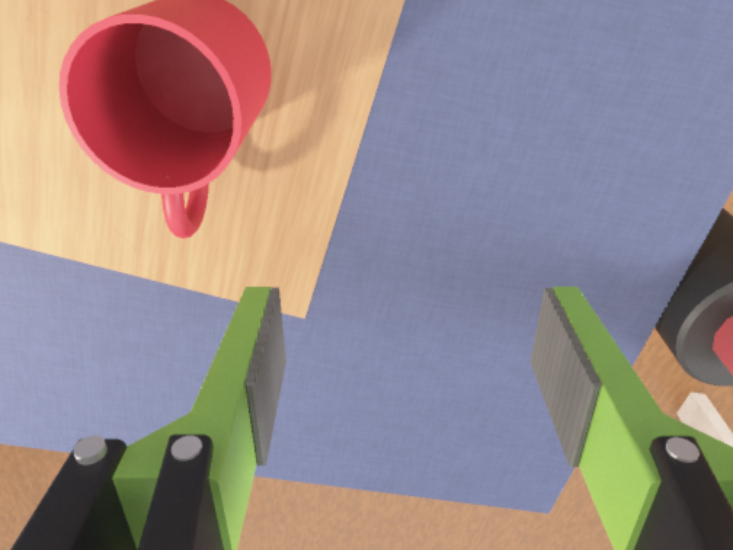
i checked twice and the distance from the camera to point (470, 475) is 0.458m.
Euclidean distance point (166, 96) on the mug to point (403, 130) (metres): 0.126
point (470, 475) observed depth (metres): 0.458
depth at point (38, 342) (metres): 0.39
